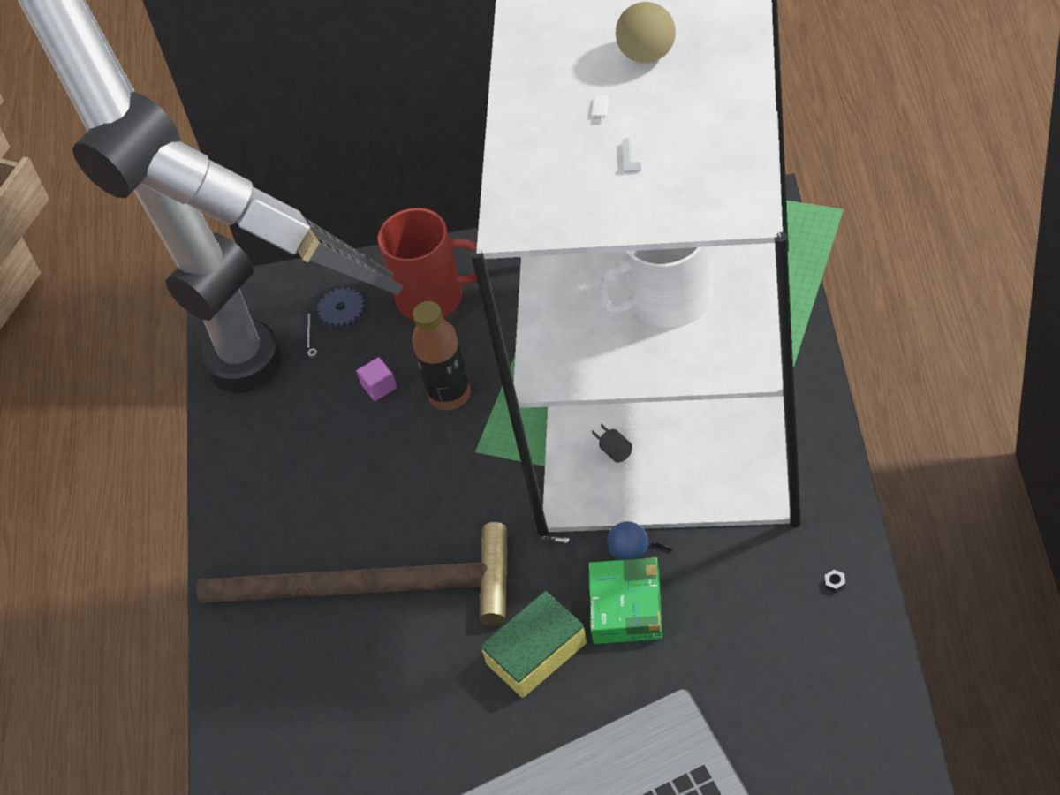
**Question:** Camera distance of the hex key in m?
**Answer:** around 1.8 metres

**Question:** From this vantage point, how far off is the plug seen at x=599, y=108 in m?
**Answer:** around 1.84 metres

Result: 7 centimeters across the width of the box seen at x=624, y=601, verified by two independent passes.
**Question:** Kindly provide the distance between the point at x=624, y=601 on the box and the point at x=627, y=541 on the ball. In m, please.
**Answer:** around 0.07 metres

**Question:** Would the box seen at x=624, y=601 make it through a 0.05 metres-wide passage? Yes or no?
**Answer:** no

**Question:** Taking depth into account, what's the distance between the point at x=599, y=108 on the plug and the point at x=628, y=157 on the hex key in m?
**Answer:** around 0.07 metres

